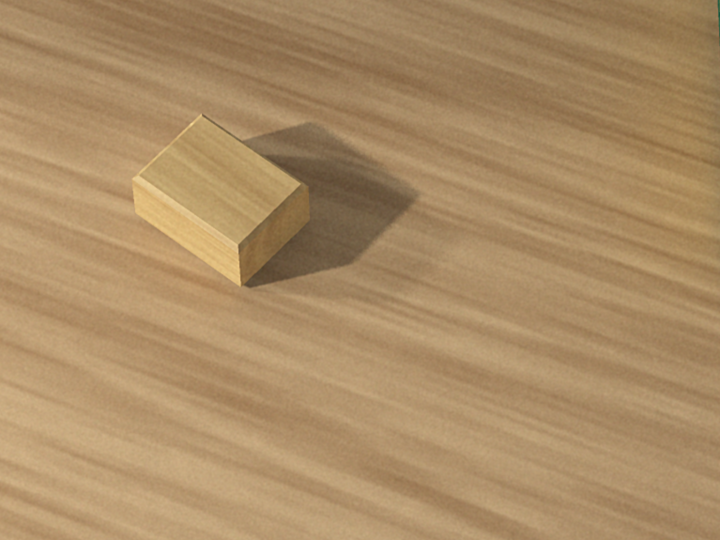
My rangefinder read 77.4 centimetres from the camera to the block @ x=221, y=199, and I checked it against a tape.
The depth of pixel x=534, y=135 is 80 centimetres.
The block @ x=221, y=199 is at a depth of 77.4 centimetres.
